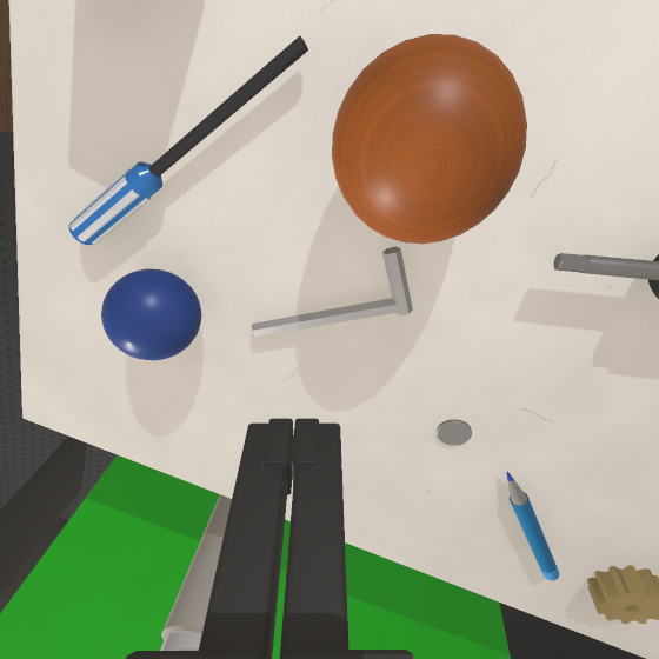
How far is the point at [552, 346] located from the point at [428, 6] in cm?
14.9
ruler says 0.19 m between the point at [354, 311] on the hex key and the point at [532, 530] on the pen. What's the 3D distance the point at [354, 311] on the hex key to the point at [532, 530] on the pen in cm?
19
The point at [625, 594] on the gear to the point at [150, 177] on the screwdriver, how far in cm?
37.7
